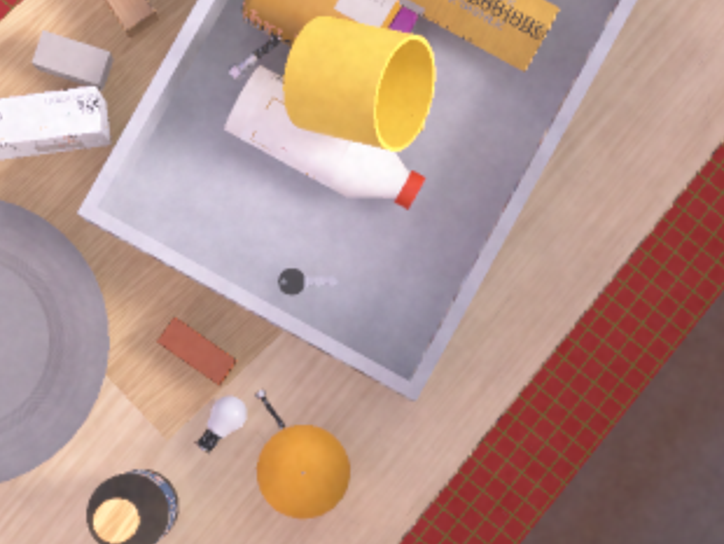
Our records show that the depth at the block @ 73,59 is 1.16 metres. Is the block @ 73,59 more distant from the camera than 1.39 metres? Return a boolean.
false
